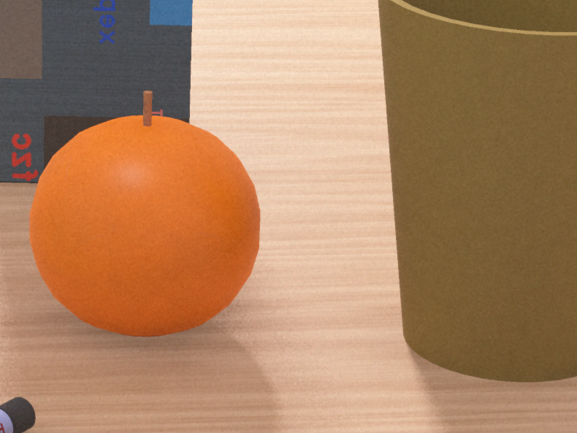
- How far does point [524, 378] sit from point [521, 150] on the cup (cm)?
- approx. 7.3 centimetres
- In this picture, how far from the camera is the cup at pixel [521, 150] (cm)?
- approx. 67.4 centimetres
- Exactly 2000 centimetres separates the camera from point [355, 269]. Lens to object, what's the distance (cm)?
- I think there's been a mix-up: it looks like 78.4 centimetres, not 2000 centimetres.
